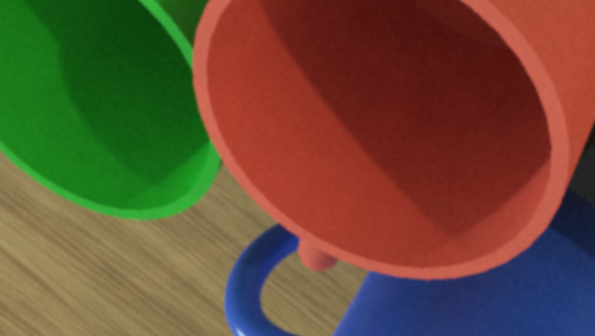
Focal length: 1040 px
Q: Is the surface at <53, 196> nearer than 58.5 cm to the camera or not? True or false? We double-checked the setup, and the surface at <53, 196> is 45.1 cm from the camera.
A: true
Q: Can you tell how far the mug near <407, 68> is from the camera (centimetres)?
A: 28.7 cm
